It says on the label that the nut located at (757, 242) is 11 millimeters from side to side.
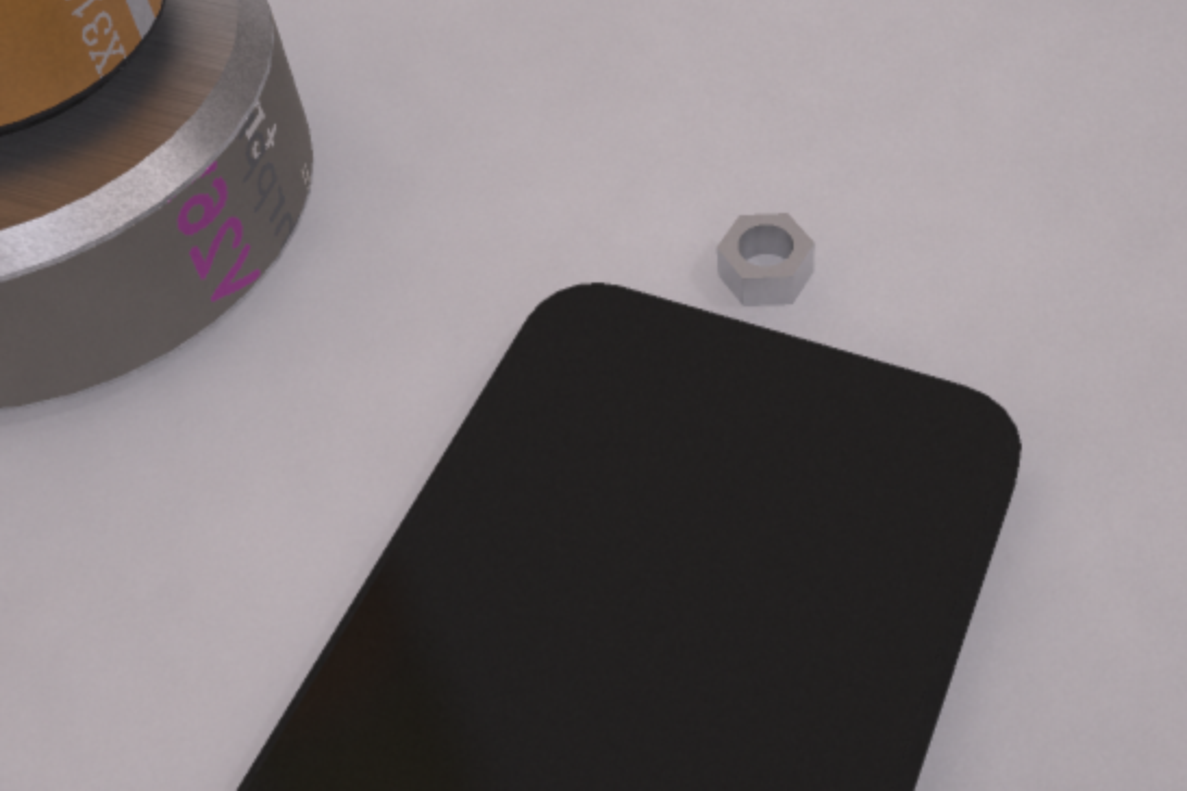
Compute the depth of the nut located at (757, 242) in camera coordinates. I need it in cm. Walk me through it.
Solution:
Real size = 1.1 cm, as given
Edge pixels: (718, 259), (814, 259)
Size in the image = 814 - 718 = 96 px
Focal length ≈ 1560 px
Distance from the camera = focal length * real size / size in the image = 1560 * 1.1 / 96 = 17.9 cm
